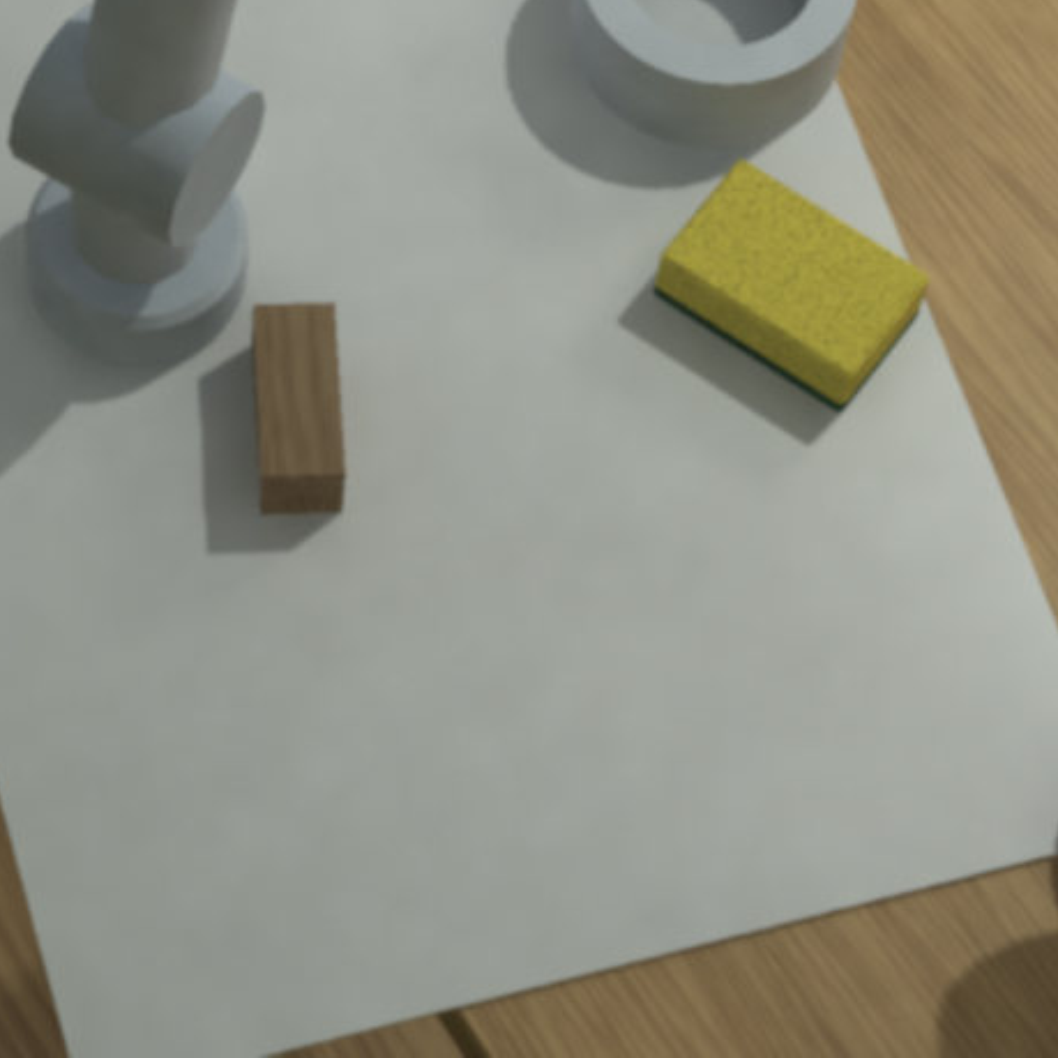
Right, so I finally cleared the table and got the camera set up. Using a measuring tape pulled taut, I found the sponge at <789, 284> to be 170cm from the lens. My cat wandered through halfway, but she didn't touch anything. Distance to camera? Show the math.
Depth ≈ 170.0 cm, as given
No estimate is needed, so the answer is 170.0 cm.
